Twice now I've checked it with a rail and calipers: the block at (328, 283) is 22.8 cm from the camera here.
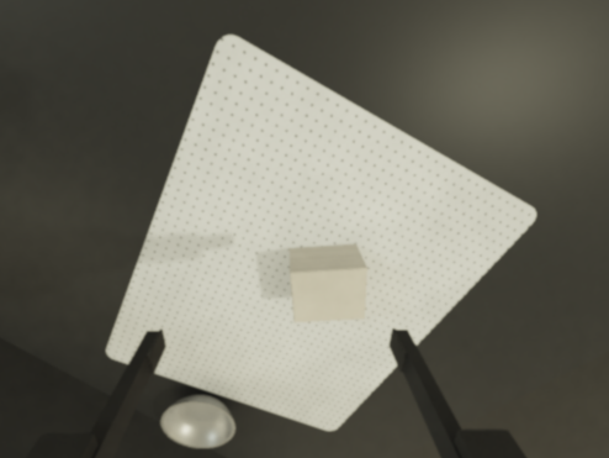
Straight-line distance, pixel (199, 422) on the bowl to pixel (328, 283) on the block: 26.8 cm.
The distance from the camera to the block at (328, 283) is 22.8 cm.
